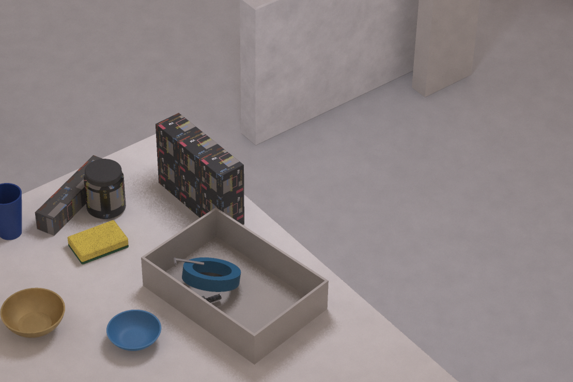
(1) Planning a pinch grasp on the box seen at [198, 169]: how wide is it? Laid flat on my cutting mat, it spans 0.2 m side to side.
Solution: 0.2 m
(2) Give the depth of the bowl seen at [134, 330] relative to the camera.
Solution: Around 2.5 m
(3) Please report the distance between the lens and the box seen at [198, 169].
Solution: Around 2.6 m
